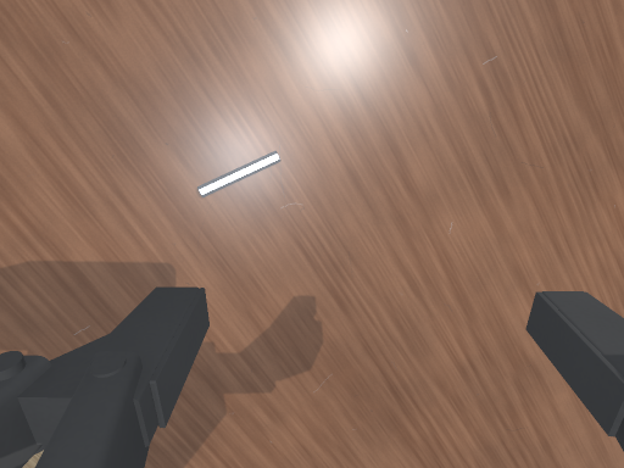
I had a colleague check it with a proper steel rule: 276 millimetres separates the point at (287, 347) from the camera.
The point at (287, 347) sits 276 millimetres from the camera.
